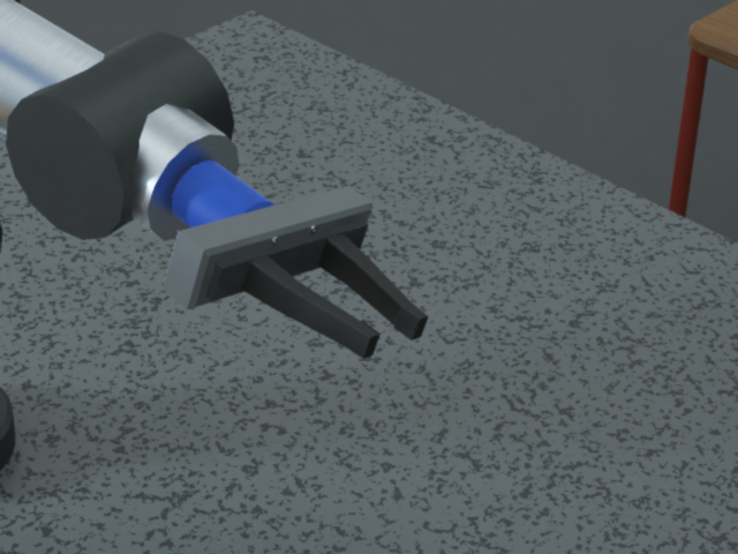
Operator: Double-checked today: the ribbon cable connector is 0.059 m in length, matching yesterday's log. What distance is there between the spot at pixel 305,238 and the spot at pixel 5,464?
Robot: ~0.43 m
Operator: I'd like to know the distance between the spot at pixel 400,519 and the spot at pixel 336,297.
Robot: ~0.29 m
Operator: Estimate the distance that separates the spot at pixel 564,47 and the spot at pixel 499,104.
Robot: ~0.27 m
